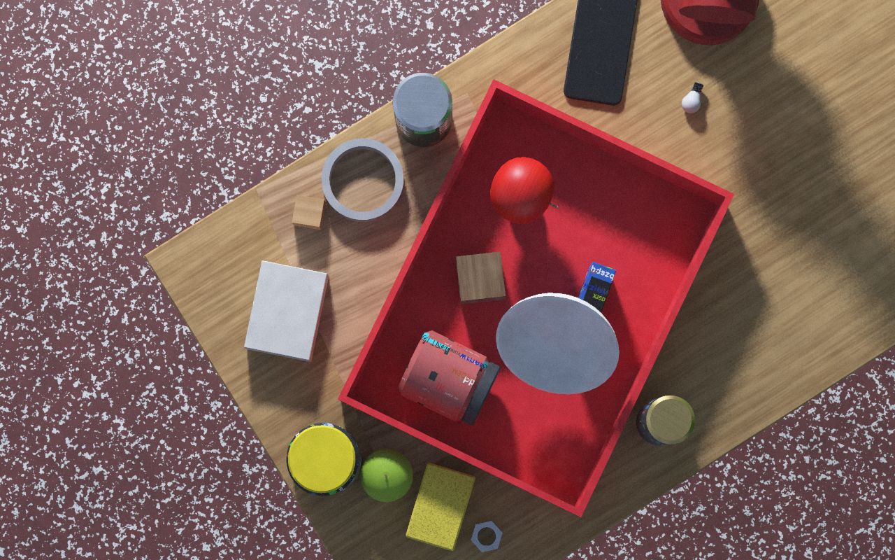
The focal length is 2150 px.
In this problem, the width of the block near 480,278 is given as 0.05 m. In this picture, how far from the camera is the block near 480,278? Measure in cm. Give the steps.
Actual size ≈ 5.0 cm (your figure)
Edge pixels: (458, 280), (503, 275)
Apparent size = √((503 - 458)² + (280 - 275)²) = 45 px
Depth = focal length · actual size / apparent size = 2150 · 5.0 / 45 = 238.9 cm
